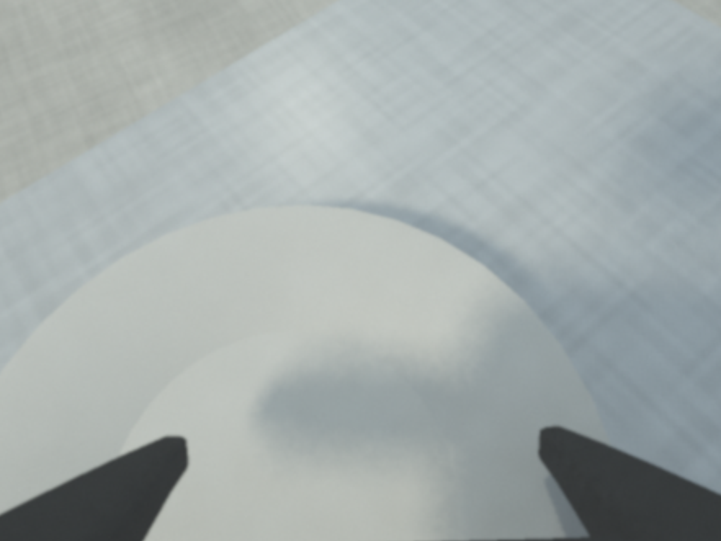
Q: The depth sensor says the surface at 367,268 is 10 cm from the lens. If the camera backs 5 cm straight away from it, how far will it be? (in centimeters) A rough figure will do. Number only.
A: 15
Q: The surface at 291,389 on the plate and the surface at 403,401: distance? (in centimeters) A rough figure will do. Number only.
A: 2
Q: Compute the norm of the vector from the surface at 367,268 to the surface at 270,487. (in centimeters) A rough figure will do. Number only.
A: 5
